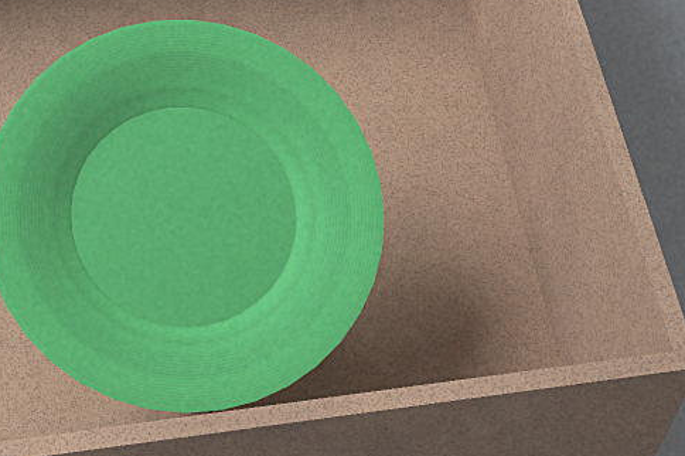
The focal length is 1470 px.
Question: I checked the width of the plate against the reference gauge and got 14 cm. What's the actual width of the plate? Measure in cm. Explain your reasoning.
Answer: Physical size ~ 14.0 cm, as given
There's nothing to calculate: the width is 14.0 cm.
